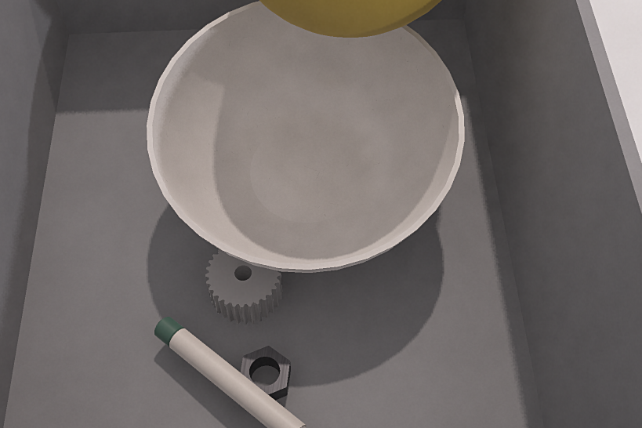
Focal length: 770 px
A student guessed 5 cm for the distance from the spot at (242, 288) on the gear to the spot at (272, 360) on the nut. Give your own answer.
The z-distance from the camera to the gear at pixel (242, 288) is 43 cm.
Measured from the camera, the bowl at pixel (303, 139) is 48 cm away.
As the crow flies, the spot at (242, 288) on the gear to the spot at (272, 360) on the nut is 4 cm.
